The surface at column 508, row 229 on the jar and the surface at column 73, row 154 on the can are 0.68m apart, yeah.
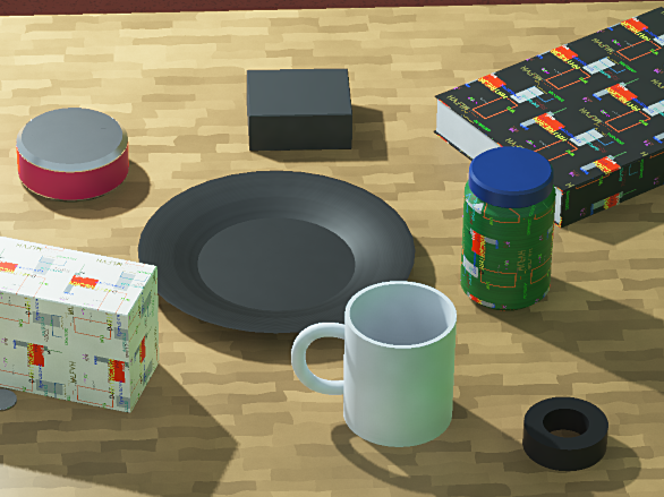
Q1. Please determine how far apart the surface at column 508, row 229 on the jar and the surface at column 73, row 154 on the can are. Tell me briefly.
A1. It's 0.68m, as stated.

